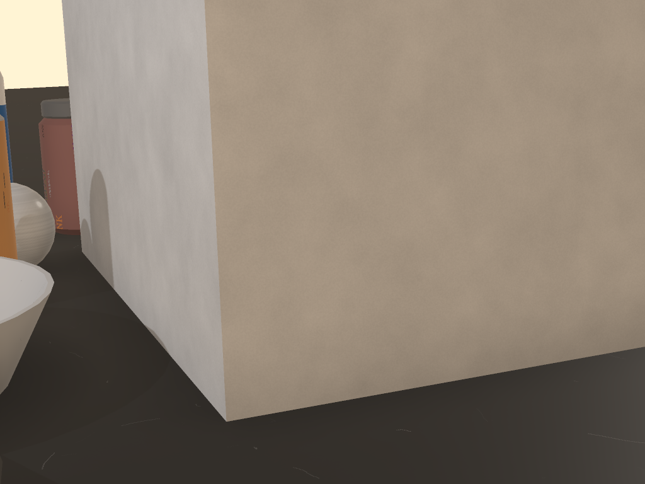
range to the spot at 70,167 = 82cm
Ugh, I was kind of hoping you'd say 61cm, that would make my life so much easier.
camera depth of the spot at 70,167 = 82cm
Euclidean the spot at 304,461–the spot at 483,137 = 17cm
